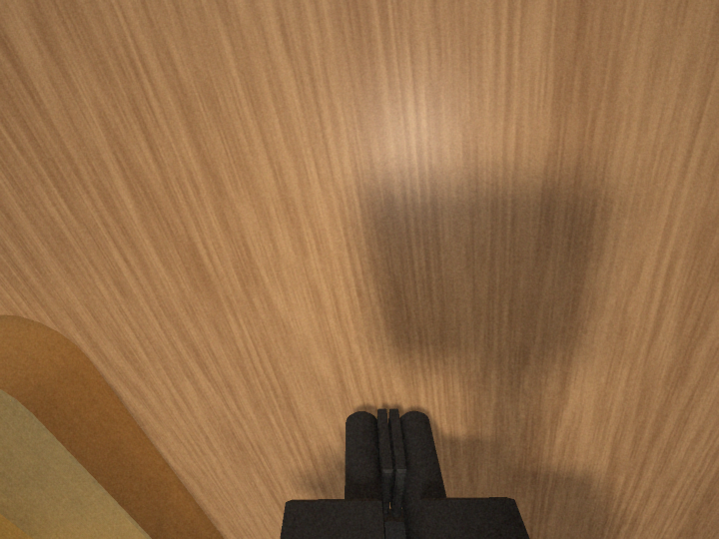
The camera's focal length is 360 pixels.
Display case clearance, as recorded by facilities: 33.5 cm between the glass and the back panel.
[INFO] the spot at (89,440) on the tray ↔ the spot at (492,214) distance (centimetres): 11.8
